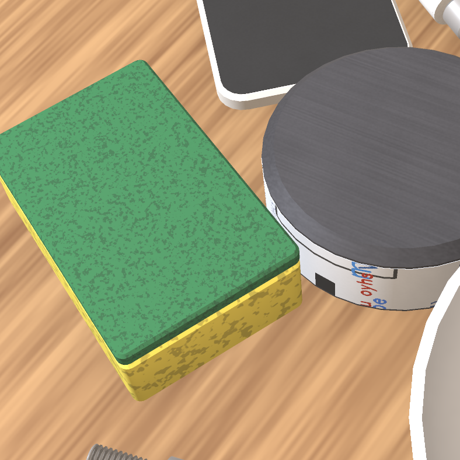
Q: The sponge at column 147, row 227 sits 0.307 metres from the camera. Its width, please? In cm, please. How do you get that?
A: Depth = 30.7 cm (your figure)
Endpoints: (57, 277), (233, 167)
Apparent size = √((233 − 57)² + (277 − 167)²) = 208 px
Focal length ≈ 990 px
True size = depth × apparent size ÷ focal length = 30.7 × 208 ÷ 990 = 6.5 cm
